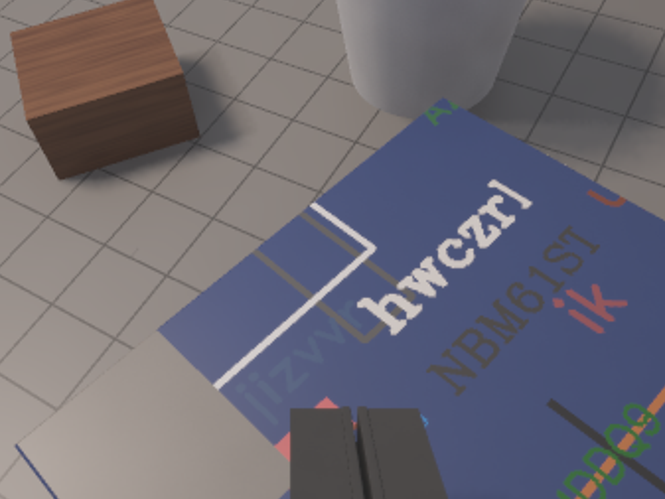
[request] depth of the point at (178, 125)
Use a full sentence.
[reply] The range from the camera to the point at (178, 125) is 240 mm.
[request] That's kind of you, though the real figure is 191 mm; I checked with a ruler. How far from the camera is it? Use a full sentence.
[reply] The camera is separated from the point at (178, 125) by 191 mm.
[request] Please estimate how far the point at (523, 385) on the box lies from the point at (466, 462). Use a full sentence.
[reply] The direct distance between the point at (523, 385) on the box and the point at (466, 462) works out to 17 mm.
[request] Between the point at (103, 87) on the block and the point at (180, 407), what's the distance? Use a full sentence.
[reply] Between the point at (103, 87) on the block and the point at (180, 407), the distance is 98 mm.
